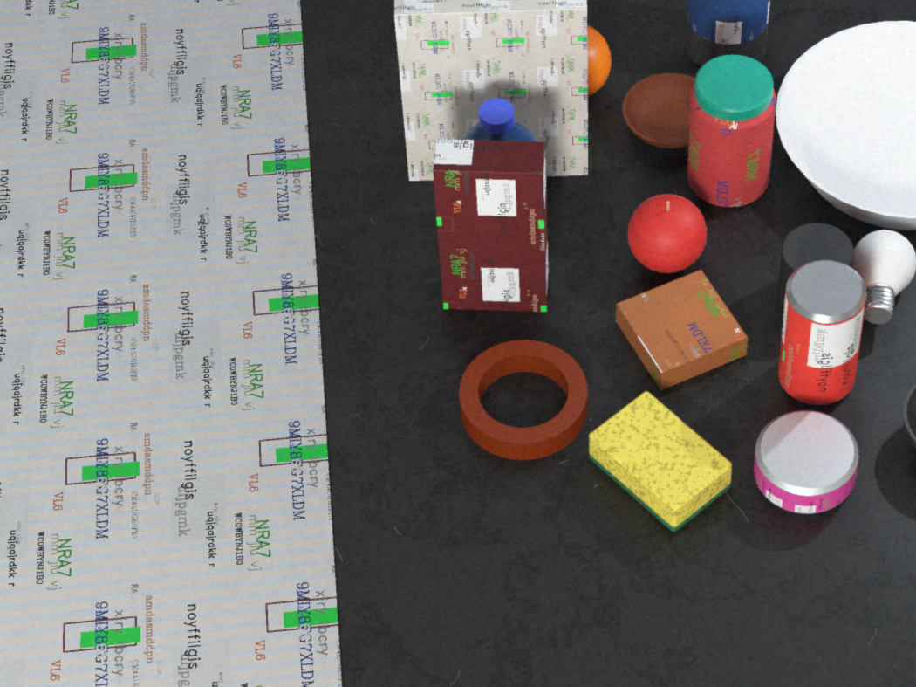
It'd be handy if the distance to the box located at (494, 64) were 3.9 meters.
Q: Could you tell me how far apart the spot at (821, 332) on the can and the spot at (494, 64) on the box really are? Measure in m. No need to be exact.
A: My estimate is 0.4 meters.
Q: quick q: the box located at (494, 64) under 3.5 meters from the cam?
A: yes
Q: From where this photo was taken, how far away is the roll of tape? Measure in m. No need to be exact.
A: Close to 2.1 meters.
